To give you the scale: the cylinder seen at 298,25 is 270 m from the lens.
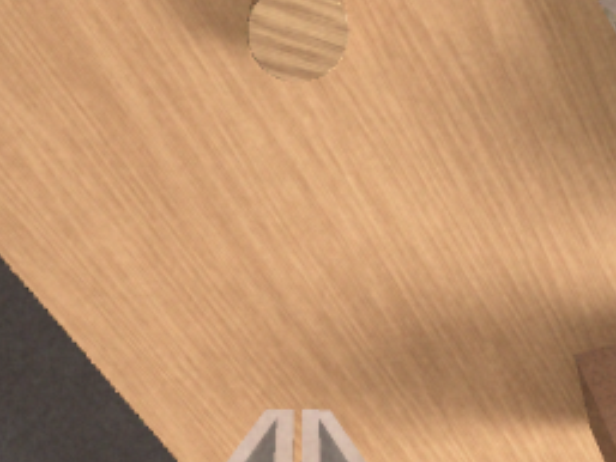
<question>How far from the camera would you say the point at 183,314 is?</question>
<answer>350 millimetres.</answer>
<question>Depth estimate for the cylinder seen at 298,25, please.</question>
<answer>Roughly 270 millimetres. The 270 m figure must have the wrong number or unit.</answer>
